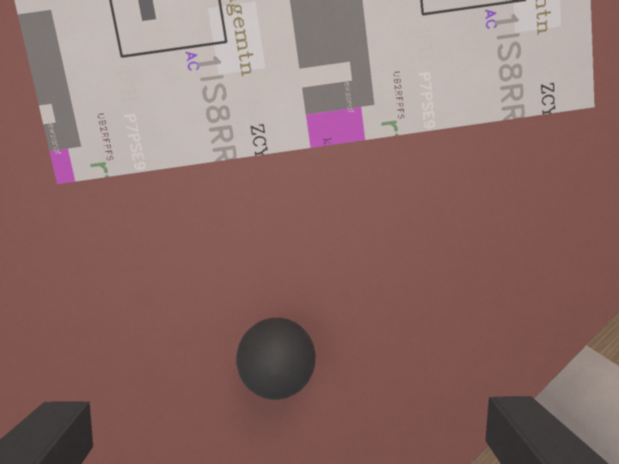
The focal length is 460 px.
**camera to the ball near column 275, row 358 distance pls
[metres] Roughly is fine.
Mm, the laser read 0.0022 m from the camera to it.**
Roughly 0.23 m. The 0.0022 m figure must have the wrong number or unit.

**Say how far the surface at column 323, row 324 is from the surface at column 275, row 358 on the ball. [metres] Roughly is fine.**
0.05 m

